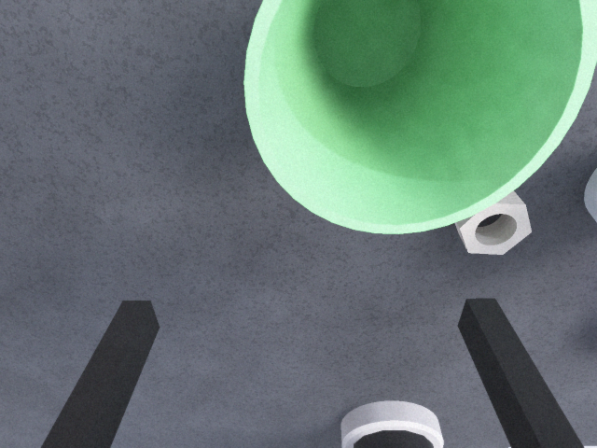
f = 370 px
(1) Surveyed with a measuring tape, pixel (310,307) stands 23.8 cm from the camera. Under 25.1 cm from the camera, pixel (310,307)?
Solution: yep
